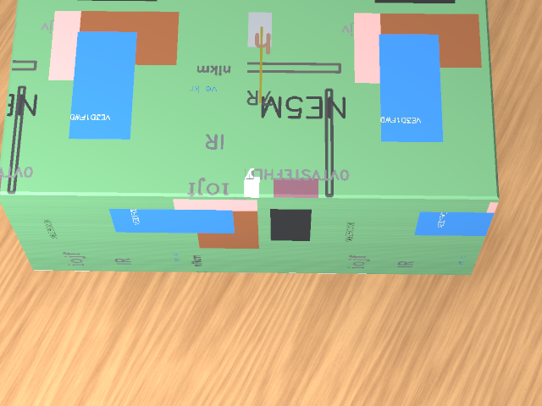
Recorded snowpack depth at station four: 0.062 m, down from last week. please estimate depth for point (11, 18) 0.517 m
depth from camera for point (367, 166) 0.414 m
